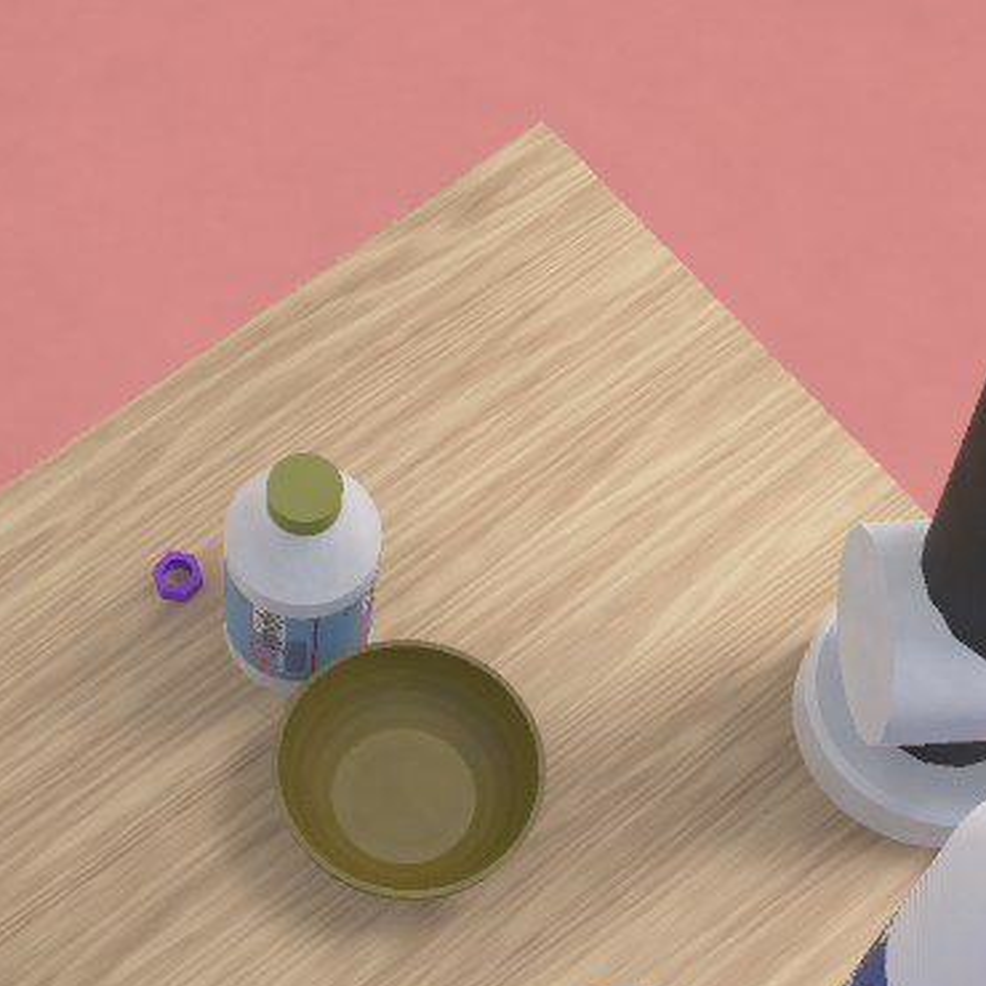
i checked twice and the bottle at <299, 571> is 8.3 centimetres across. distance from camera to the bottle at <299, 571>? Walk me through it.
Physical size ≈ 8.3 cm (given)
Edge pixels: (225, 572), (377, 572)
Apparent size = 377 − 225 = 152 px
Focal length ≈ 2760 px
Depth = focal length × physical size / apparent size = 2760 × 8.3 / 152 = 150.7 cm
